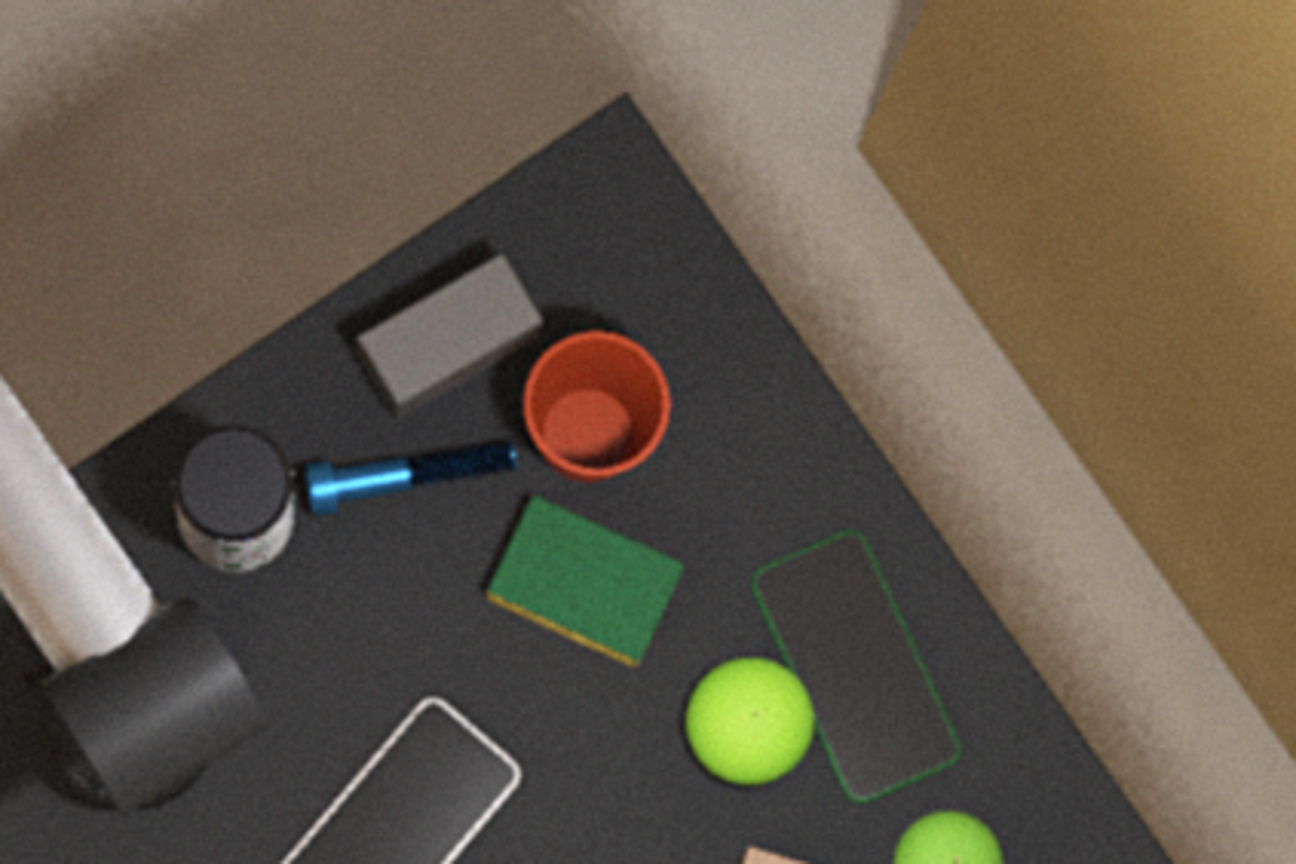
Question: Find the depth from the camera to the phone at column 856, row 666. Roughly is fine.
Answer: Approximately 300 cm

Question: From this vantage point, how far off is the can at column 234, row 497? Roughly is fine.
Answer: Approximately 289 cm

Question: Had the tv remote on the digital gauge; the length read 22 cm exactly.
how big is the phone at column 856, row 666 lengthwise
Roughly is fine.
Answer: Approximately 15 cm

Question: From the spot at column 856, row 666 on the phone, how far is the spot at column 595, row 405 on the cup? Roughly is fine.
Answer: Approximately 21 cm

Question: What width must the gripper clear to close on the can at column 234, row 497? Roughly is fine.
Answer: Approximately 6 cm

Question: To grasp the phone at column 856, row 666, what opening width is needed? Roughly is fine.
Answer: Approximately 7 cm

